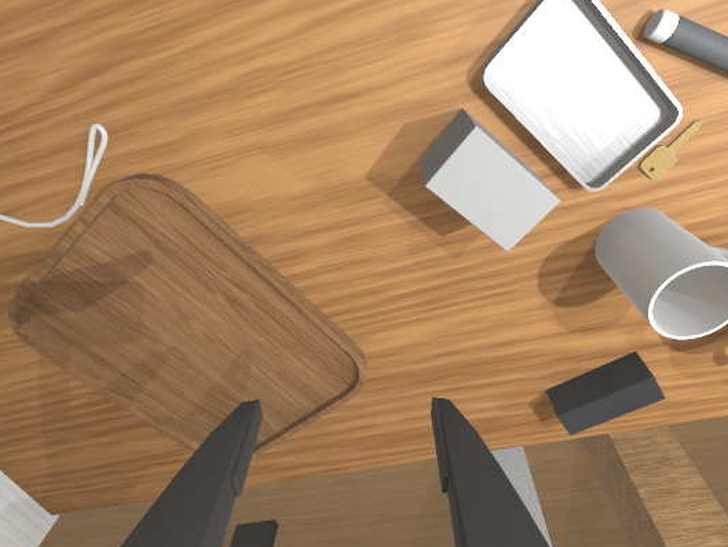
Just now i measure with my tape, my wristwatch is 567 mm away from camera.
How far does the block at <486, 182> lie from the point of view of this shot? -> It's roughly 297 mm from the lens.
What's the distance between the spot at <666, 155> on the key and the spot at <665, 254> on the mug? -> Around 94 mm, point to point.
